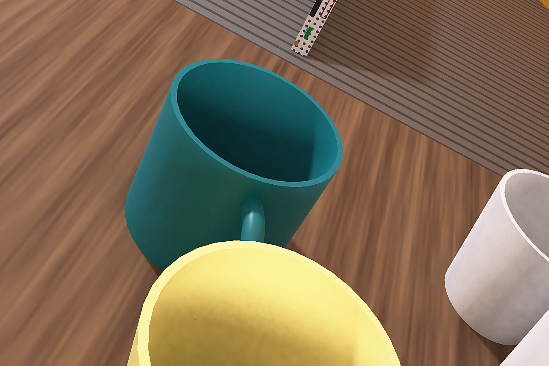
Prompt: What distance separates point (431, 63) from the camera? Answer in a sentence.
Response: I'd say 266.1 cm.

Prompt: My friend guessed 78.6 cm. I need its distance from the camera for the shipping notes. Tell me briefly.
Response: 266.1 cm.

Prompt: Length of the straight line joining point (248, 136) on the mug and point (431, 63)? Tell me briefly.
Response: Close to 242 cm.

